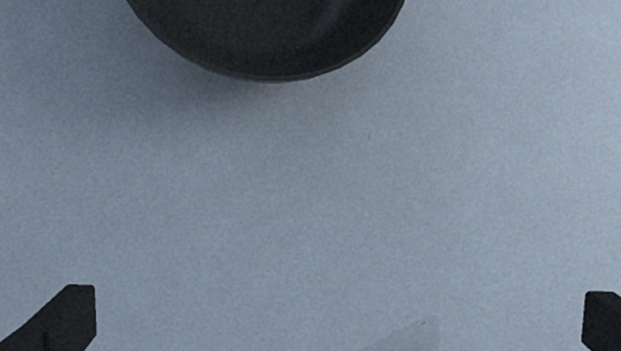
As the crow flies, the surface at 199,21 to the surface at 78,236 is 14.9 centimeters.
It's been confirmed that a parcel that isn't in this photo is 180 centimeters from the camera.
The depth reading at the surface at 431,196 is 38.2 centimeters.
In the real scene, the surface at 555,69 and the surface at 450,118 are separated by 8.9 centimeters, point to point.
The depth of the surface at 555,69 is 42.7 centimeters.
